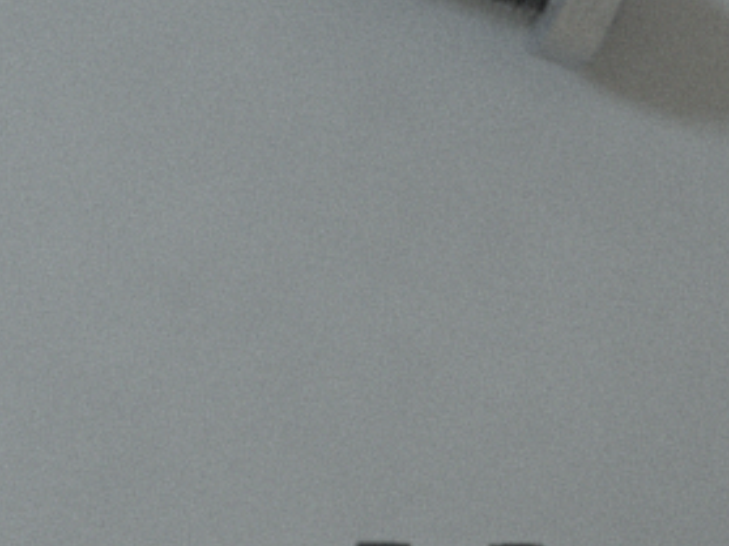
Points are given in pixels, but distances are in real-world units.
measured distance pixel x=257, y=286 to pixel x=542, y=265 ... 5.7 centimeters
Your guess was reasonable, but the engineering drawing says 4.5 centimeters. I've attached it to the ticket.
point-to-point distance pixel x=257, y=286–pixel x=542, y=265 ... 4.5 centimeters
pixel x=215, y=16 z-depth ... 16.7 centimeters
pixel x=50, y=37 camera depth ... 16.6 centimeters
